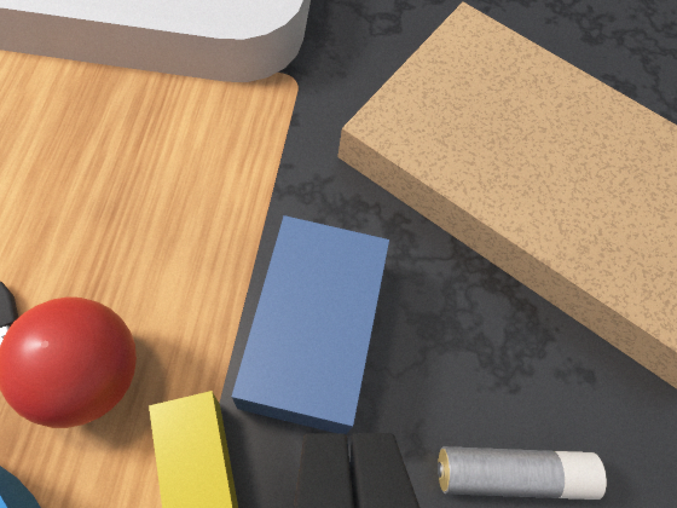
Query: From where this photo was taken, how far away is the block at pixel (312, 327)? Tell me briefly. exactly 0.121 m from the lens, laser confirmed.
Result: Seen from the camera, the block at pixel (312, 327) lies at a depth of 0.121 m.
